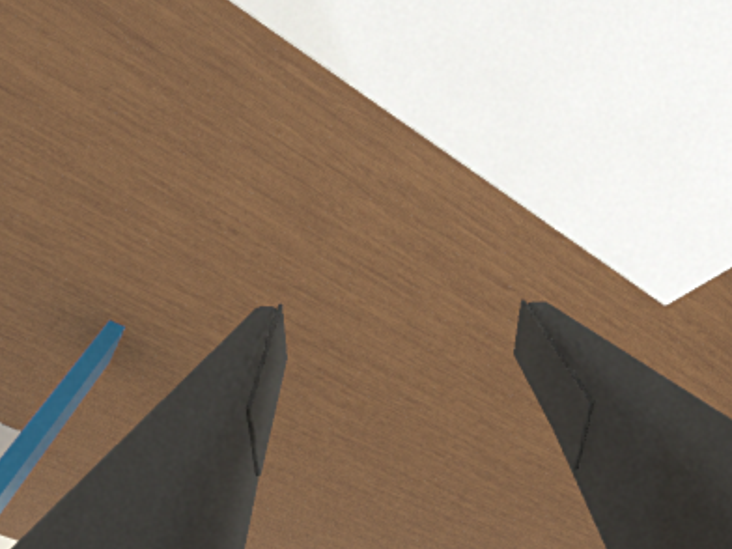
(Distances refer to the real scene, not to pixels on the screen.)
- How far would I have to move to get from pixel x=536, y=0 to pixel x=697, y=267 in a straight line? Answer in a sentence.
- It comes to 15.8cm.
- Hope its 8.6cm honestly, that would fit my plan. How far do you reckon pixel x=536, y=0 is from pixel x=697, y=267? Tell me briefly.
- About 15.8cm, straight-line.
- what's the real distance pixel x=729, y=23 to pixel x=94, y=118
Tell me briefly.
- Roughly 111.8cm in a straight line.
